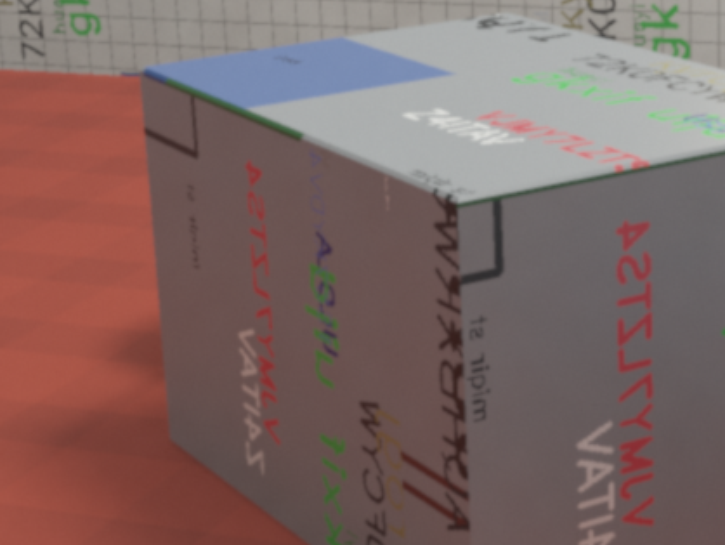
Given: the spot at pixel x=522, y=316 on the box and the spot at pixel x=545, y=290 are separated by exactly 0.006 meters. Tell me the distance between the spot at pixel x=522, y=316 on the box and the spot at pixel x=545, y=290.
Straight line: 0.006 meters.
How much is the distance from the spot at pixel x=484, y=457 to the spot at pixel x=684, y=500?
0.046 meters
